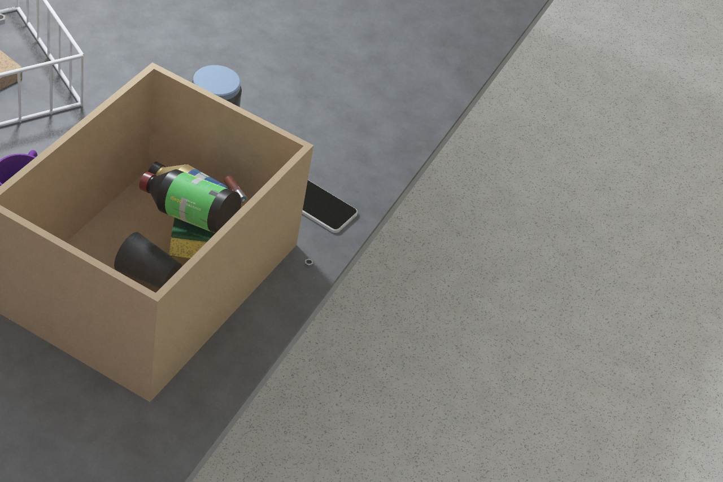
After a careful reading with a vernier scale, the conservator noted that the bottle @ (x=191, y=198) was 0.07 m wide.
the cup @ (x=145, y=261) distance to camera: 2.24 m
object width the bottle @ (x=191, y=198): 0.07 m
